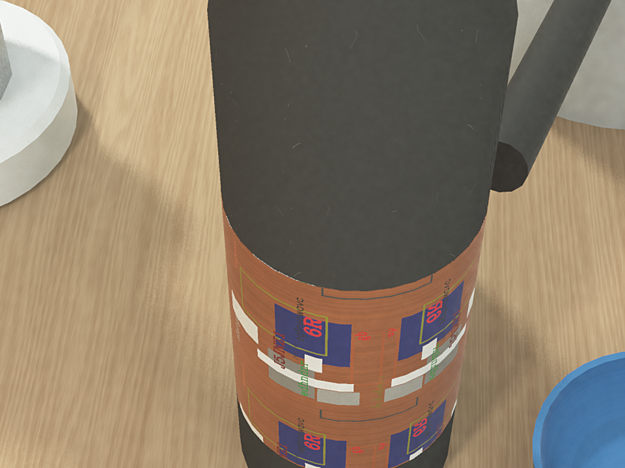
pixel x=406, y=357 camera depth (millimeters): 442
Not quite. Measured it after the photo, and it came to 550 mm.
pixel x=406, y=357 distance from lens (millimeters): 550
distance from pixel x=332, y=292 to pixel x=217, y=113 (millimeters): 82
